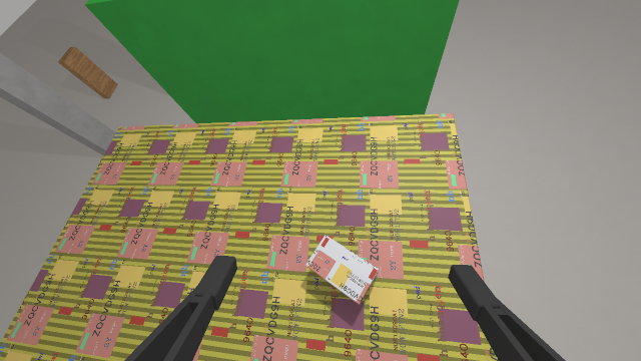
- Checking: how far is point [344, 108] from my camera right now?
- Close to 79 centimetres.
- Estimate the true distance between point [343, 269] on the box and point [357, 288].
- Just about 3 centimetres.
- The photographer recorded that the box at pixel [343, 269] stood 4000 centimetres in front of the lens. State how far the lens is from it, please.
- 4000 centimetres can't be right. It looks like about 35 centimetres.
